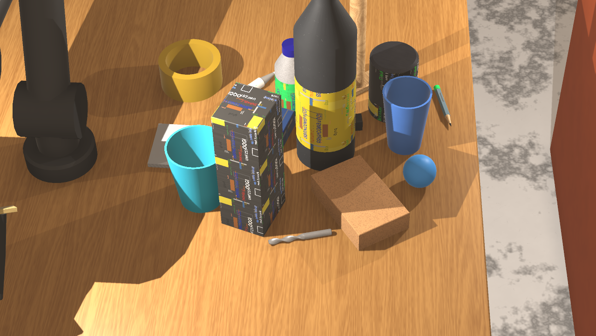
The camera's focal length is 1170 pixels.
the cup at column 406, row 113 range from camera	5.5 feet.
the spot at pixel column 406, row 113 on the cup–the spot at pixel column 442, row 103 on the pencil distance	0.5 feet.
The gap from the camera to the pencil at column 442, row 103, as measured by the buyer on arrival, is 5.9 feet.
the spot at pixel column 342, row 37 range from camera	5.1 feet.
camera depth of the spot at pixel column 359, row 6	5.6 feet.
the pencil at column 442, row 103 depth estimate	5.9 feet.
